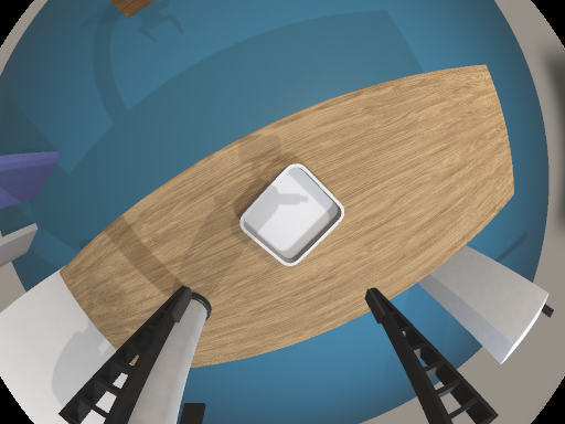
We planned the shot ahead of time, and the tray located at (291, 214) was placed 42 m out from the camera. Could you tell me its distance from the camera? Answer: That 42 m doesn't fit this picture. I'd estimate 41.6 cm.
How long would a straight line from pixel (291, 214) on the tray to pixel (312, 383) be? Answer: 205.8 cm
